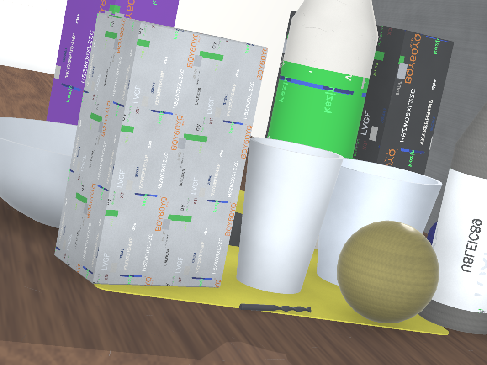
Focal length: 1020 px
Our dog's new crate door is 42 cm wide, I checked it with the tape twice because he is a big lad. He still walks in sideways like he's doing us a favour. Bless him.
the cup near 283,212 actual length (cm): 11
